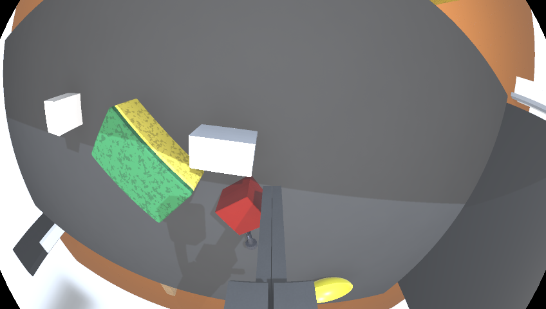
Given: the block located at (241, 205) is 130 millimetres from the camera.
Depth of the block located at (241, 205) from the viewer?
130 millimetres
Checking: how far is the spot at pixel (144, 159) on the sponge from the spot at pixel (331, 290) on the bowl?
approx. 343 millimetres
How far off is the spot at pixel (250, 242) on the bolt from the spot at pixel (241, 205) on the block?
approx. 76 millimetres
